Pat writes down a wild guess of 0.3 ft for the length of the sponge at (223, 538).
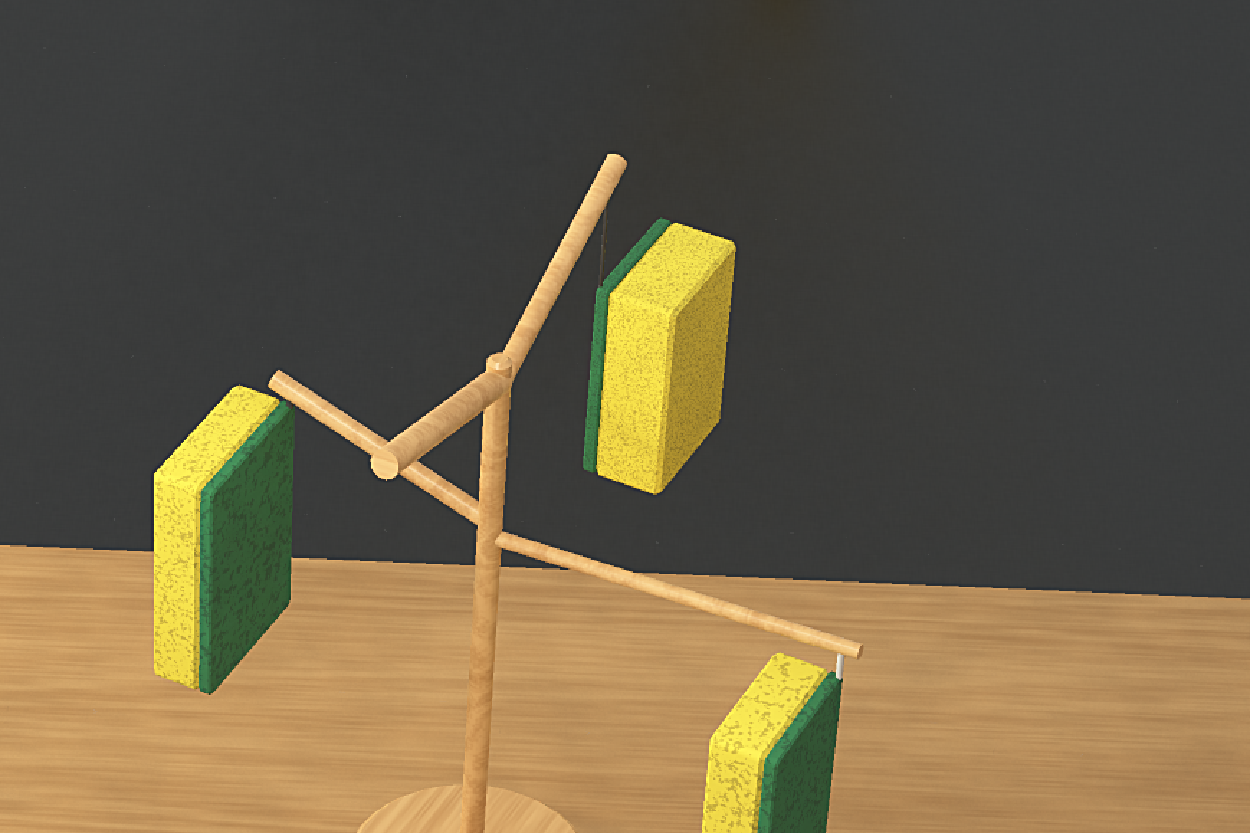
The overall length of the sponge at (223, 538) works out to 0.4 ft.
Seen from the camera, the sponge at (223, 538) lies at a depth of 7.2 ft.
